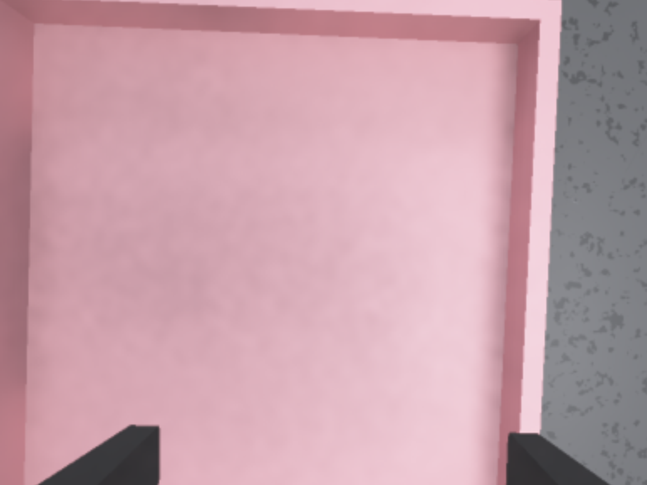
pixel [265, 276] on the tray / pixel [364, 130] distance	67 mm
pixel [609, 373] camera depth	228 mm
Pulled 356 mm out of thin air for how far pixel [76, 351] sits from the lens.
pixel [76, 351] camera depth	232 mm
